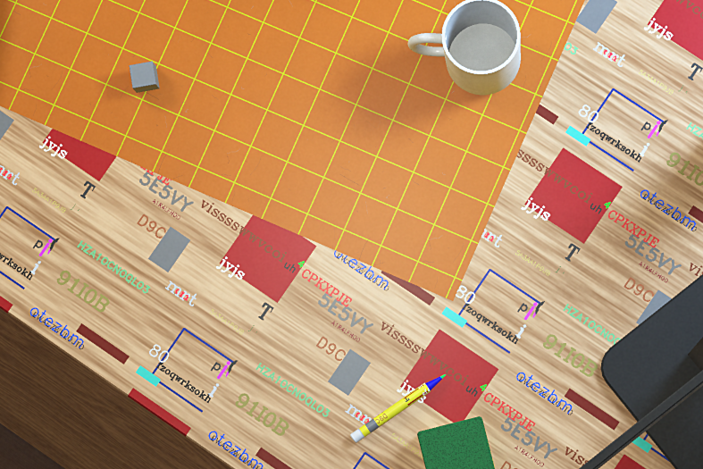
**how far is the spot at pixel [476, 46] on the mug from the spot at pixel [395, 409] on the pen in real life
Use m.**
around 0.39 m

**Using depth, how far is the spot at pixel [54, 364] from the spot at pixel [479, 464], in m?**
around 1.1 m

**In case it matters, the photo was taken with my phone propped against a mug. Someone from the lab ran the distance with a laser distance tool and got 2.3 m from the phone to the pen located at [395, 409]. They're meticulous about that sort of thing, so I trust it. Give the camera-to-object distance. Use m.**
2.3 m

